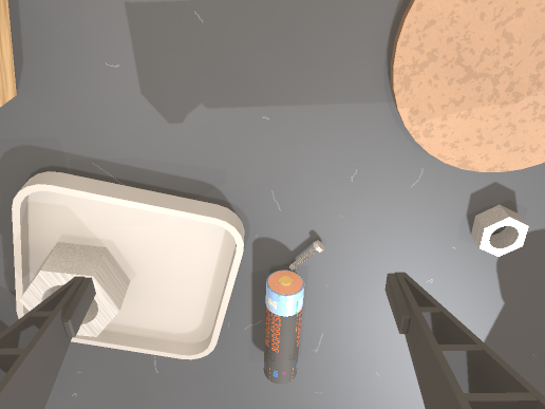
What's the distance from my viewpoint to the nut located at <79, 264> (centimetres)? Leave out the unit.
20
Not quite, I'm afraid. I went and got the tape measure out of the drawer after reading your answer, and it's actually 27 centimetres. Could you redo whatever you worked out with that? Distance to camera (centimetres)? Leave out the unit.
27
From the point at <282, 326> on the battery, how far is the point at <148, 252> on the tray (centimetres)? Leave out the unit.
9.9
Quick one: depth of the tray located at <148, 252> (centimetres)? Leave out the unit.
29
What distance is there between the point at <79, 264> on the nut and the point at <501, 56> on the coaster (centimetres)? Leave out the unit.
25.6
